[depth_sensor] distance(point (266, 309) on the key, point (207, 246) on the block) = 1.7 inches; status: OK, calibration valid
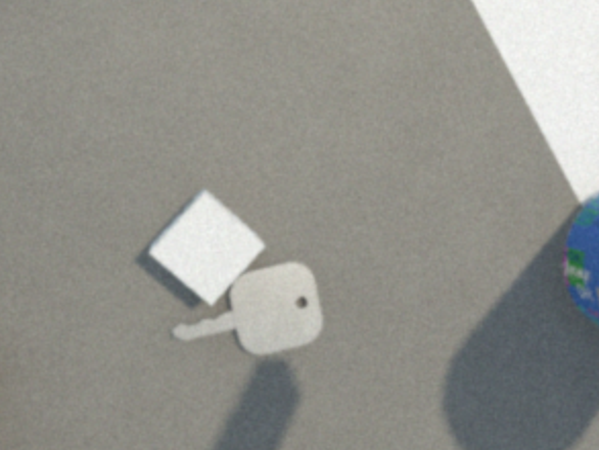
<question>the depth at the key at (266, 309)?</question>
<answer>12.3 inches</answer>
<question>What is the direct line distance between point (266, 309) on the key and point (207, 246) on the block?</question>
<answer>1.7 inches</answer>
